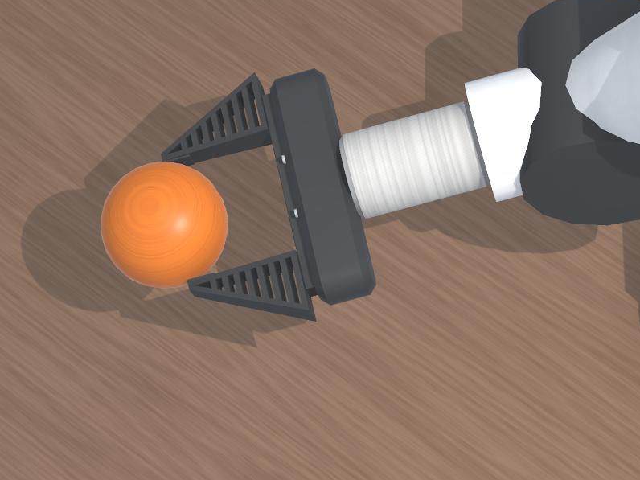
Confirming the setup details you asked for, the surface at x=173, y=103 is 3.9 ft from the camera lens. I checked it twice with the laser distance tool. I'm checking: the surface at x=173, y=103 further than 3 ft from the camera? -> Yes
